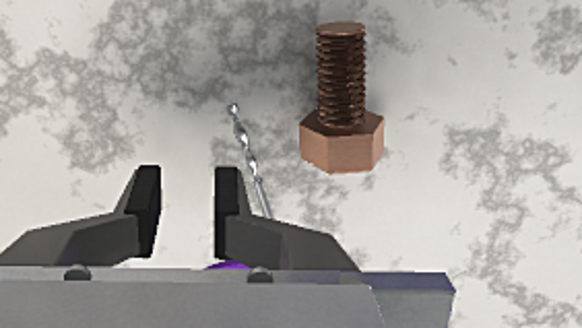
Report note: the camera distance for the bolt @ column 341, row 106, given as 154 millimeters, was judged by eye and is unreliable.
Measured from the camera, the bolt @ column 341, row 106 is 163 millimeters away.
